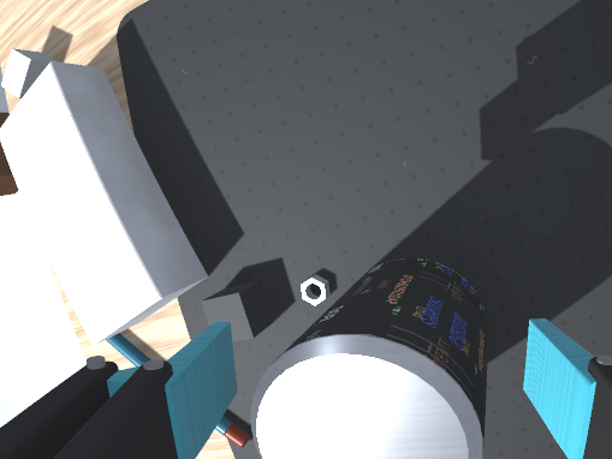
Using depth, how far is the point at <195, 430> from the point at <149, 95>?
22 centimeters
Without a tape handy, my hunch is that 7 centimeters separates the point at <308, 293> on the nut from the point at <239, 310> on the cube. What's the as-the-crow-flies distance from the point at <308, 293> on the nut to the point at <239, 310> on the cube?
4 centimeters
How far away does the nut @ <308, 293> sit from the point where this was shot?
25 centimeters
